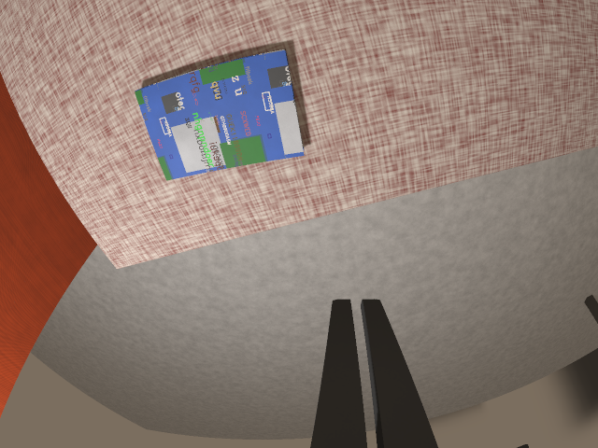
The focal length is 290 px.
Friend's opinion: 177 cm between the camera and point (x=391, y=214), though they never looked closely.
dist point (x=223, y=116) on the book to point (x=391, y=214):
109 cm
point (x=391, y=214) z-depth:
127 cm
